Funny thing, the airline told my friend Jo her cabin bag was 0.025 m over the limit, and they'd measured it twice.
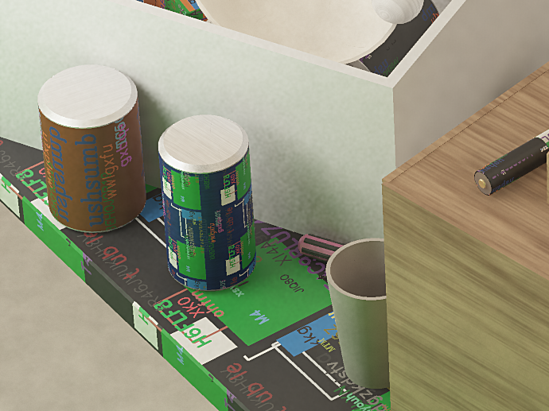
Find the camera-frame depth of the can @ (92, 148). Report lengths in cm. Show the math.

Actual size ≈ 12.7 cm
Opposite edges: (84, 65), (101, 232)
Size in pixels = √((101 - 84)² + (232 - 65)²) = 168 px
Focal length ≈ 4270 px
Depth = focal length · actual size / size in pixels = 4270 · 12.7 / 168 = 322.8 cm
